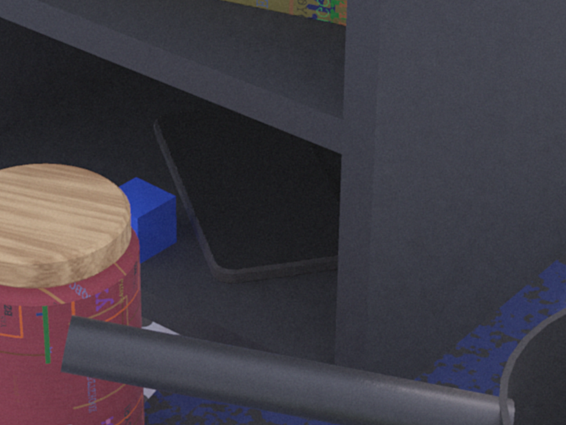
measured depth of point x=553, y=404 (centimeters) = 84
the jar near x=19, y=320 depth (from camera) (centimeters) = 81
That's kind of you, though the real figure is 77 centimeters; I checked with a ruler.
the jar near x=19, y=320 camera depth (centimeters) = 77
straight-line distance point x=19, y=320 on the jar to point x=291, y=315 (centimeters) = 17
